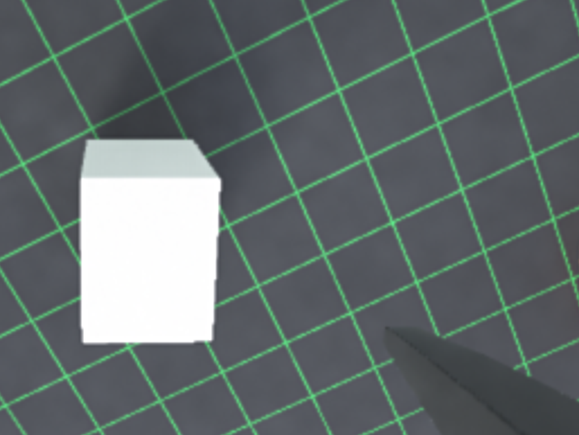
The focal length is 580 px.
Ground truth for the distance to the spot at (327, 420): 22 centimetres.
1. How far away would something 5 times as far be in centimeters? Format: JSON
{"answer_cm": 110}
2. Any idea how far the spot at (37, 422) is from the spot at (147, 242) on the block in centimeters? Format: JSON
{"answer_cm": 10.1}
